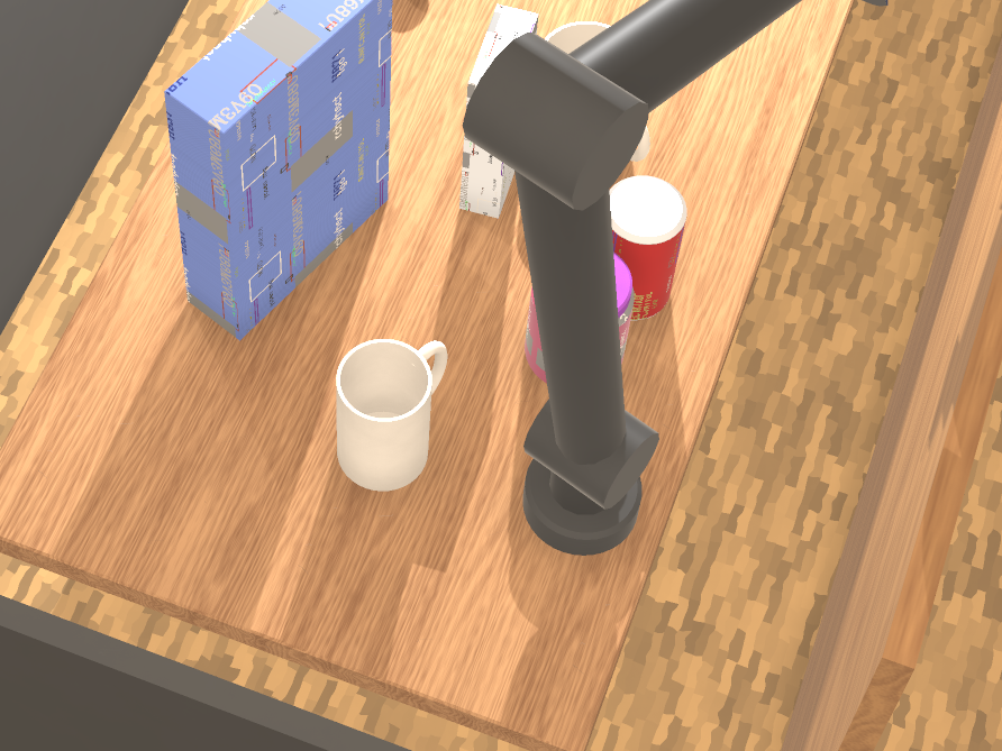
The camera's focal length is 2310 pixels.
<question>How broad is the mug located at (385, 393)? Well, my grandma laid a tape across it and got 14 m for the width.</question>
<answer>I think there's been a mix-up: it looks like 0.07 m, not 14 m.</answer>
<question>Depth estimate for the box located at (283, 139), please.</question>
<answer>1.75 m</answer>
